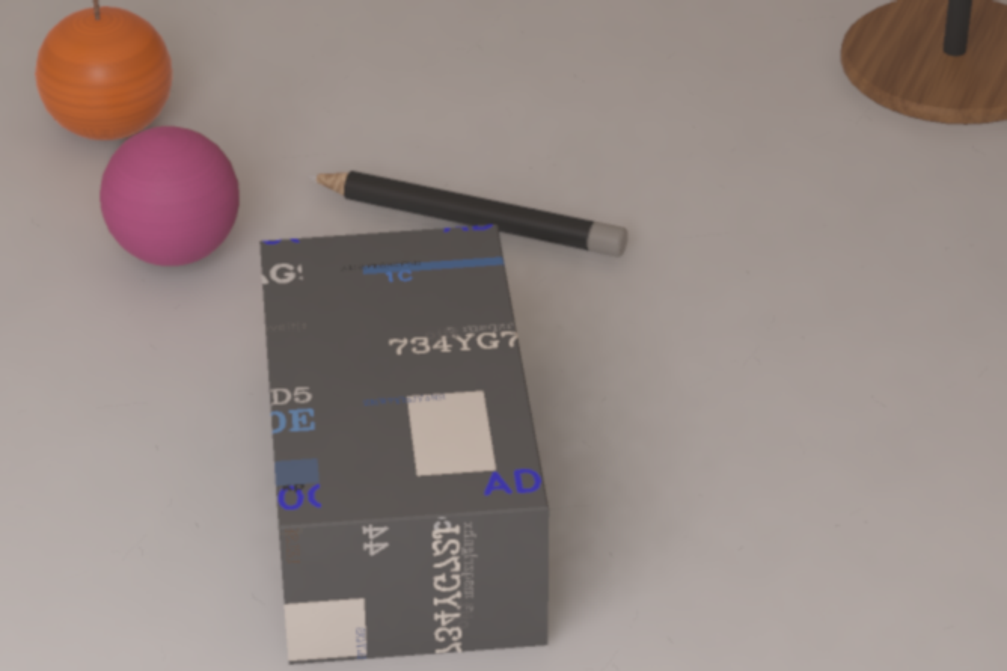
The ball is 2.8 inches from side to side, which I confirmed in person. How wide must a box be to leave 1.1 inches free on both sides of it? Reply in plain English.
That comes to 5 inches.
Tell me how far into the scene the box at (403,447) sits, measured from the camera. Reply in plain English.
The camera is 47.1 inches from the box at (403,447).
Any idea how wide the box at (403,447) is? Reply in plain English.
4.5 inches
